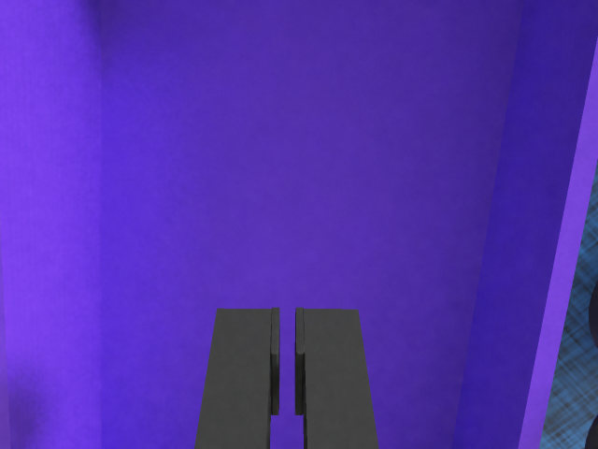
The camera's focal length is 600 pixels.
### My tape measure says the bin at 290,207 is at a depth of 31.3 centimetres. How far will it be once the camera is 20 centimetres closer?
11.3 centimetres

